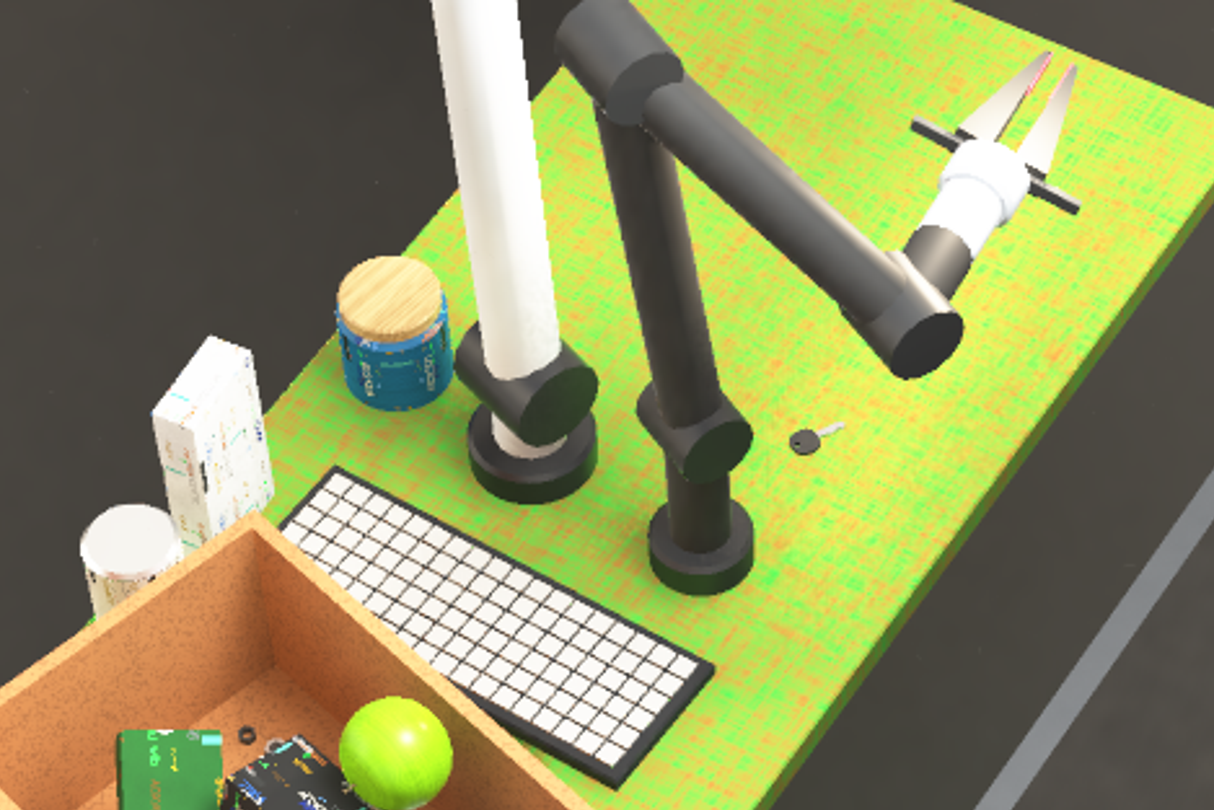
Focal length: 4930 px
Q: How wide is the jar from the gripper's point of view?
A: I'd estimate 0.08 meters.
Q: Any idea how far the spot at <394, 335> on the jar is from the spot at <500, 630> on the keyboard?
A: My estimate is 0.25 meters.
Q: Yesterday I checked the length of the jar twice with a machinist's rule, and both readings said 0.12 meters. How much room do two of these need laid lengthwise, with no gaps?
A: That comes to 0.24 meters.
